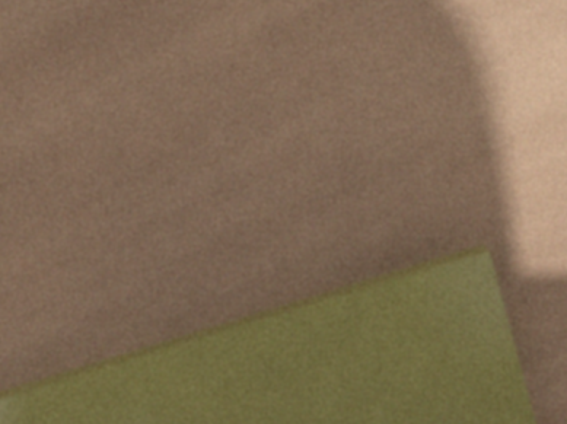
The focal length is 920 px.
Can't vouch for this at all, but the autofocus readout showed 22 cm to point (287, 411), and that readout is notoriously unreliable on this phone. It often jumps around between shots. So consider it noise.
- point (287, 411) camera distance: 12.9 cm
